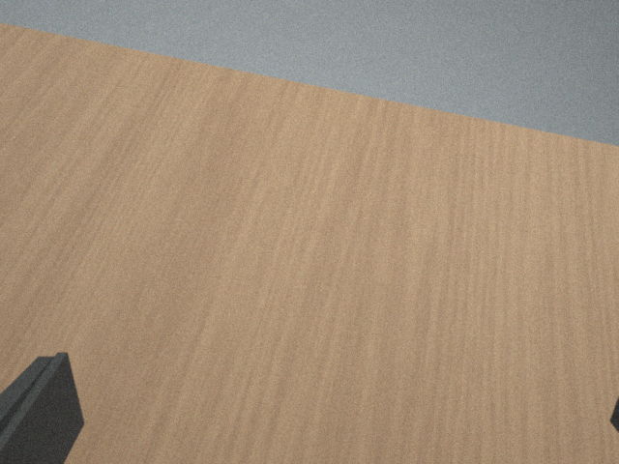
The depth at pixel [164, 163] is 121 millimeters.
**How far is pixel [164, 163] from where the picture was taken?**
121 millimeters

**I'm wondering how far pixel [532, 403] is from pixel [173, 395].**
69 millimeters

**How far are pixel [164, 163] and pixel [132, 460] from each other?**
68 millimeters

